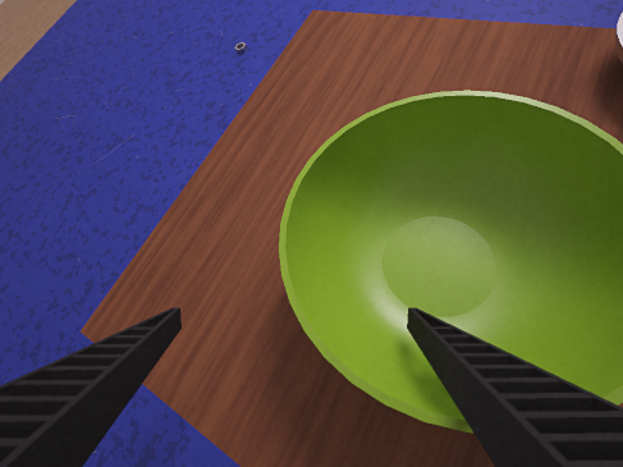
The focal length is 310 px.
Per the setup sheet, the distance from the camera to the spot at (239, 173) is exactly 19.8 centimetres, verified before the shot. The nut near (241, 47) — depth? Roughly 24.9 centimetres
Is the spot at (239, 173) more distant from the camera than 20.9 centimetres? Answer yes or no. No
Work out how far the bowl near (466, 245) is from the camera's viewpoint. Roughly 14.3 centimetres
